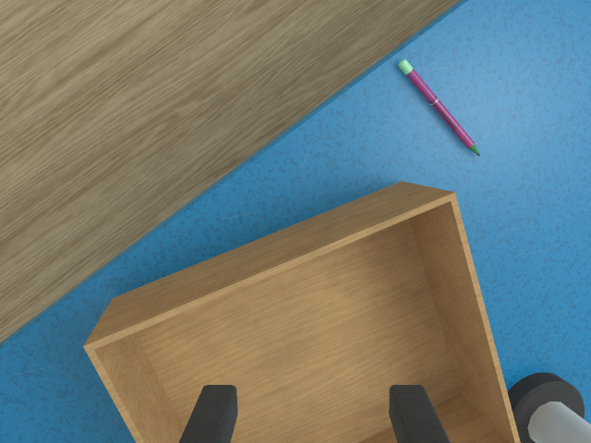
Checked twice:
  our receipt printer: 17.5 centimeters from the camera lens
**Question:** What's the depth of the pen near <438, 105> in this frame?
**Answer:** 35.3 centimeters

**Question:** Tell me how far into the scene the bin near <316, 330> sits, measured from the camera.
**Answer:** 37.5 centimeters

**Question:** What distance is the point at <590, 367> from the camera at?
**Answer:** 45.1 centimeters

